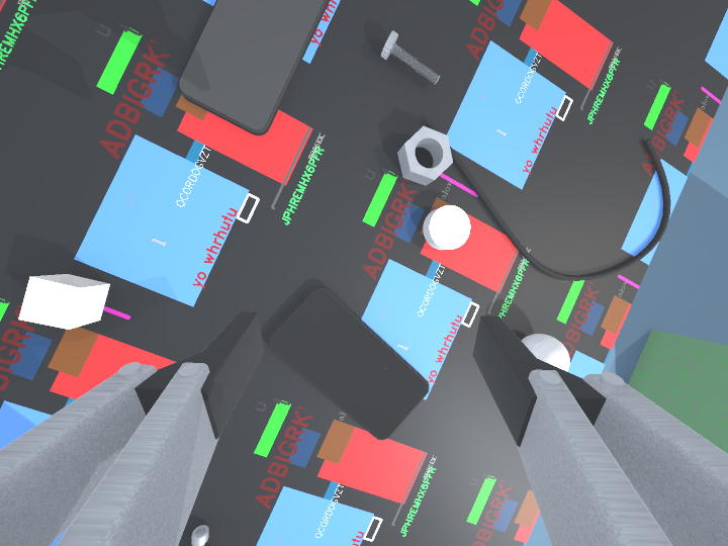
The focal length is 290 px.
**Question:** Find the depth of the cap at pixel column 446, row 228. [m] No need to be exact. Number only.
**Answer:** 0.25

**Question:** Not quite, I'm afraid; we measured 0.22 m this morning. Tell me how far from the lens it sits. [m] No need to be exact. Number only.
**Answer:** 0.22

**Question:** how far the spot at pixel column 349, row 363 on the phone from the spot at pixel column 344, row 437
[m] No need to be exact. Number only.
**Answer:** 0.06

